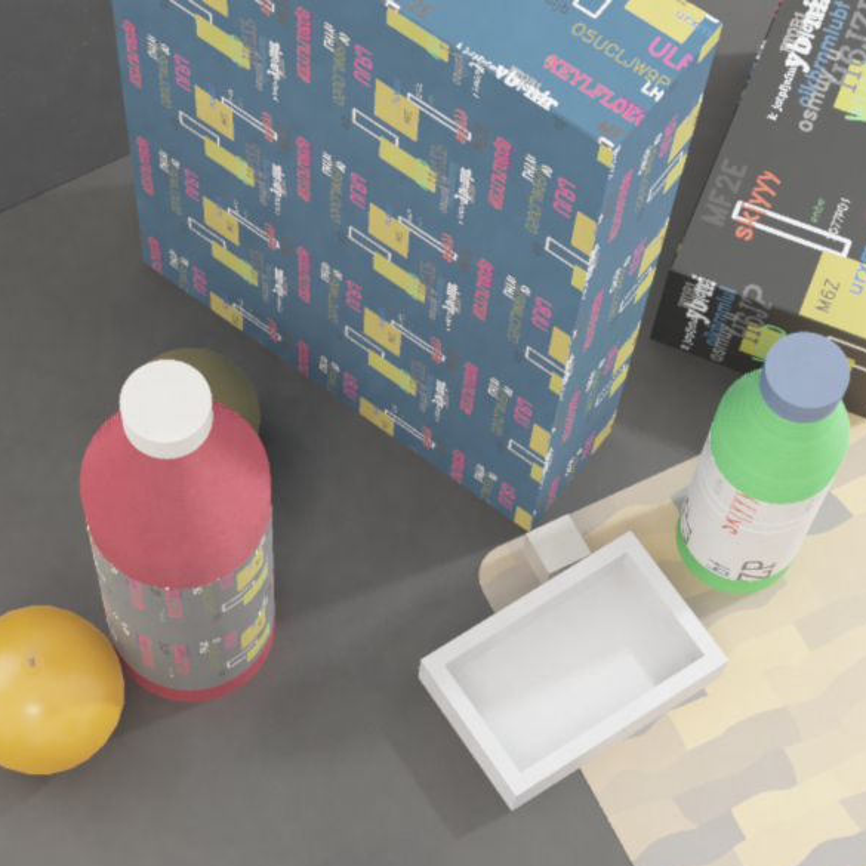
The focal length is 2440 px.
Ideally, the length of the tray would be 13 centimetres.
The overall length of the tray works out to 10 centimetres.
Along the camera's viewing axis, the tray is 99 centimetres out.
